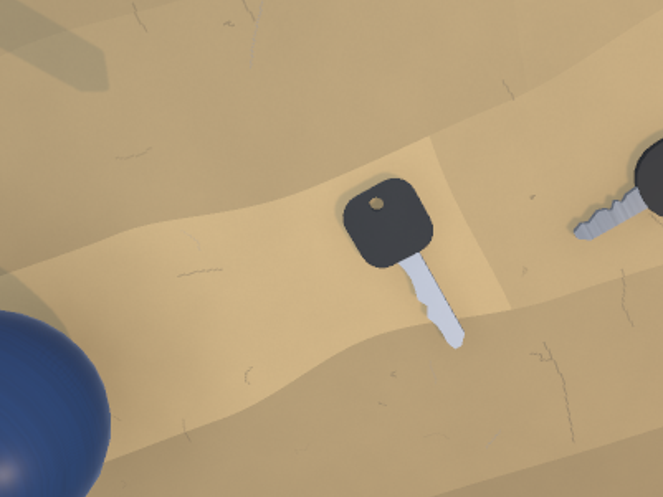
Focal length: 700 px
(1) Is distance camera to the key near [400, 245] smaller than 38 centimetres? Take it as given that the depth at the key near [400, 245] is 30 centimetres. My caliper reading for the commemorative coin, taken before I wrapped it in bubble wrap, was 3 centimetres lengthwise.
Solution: yes
